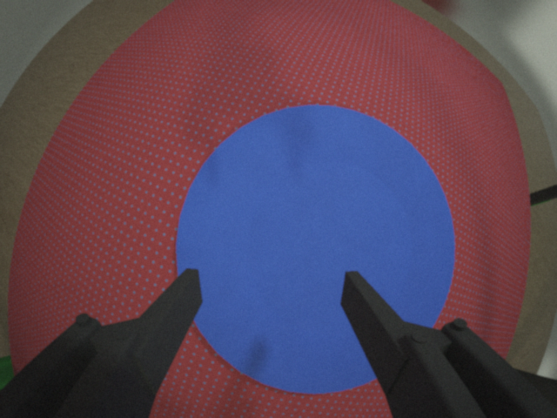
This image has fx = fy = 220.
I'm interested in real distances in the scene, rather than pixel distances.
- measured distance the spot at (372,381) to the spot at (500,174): 36.2 cm
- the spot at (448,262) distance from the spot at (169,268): 26.4 cm
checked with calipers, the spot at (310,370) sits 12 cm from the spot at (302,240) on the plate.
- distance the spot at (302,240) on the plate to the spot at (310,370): 12 cm
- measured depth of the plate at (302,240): 18.6 cm
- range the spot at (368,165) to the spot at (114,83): 35.7 cm
